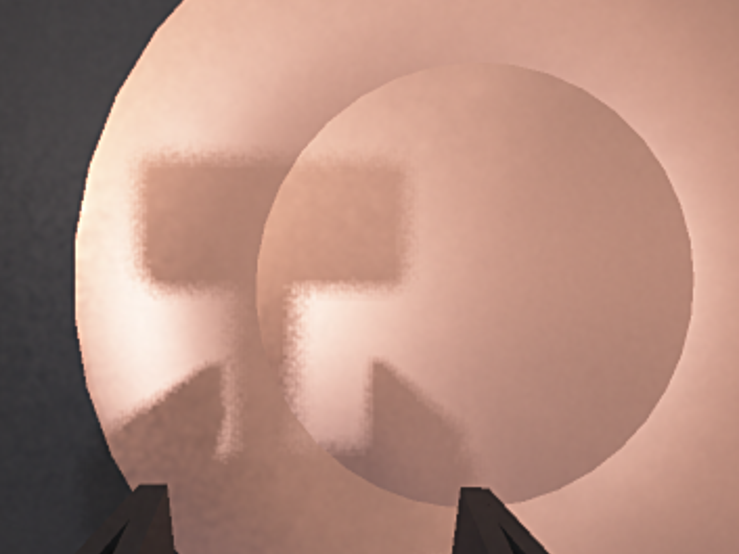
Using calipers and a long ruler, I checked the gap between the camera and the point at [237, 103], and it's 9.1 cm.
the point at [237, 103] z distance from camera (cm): 9.1
